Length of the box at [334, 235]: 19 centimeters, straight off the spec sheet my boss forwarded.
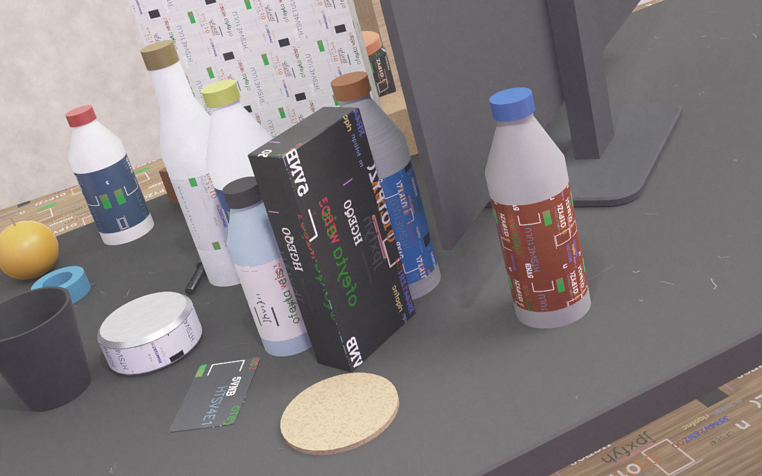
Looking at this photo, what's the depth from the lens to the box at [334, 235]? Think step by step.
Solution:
True size = 19.0 cm, as given
Edge pixels: (299, 122), (376, 348)
Size in the image = sqrt((376 - 299)^2 + (348 - 122)^2) = 239 px
Focal length: about 970 px
Depth = focal length * true size / size in the image = 970 * 19.0 / 239 = 77.1 cm
